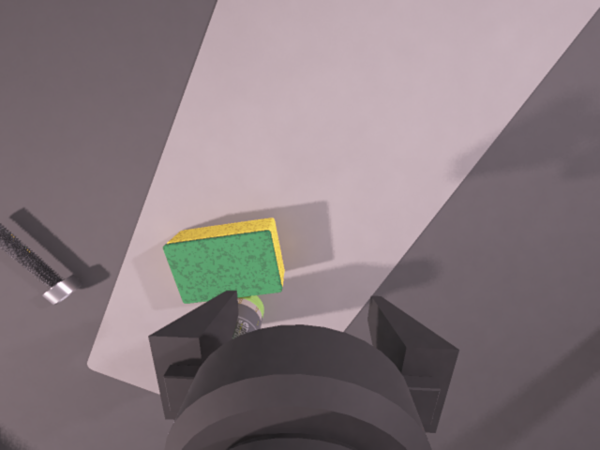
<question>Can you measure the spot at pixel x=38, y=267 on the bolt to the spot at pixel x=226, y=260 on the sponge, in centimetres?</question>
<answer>20 cm.</answer>
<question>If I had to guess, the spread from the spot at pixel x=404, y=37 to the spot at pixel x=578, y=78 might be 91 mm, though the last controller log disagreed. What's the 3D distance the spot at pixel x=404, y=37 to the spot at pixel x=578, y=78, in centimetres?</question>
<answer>15.1 cm.</answer>
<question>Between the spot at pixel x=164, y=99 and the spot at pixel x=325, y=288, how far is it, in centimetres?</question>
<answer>23.8 cm.</answer>
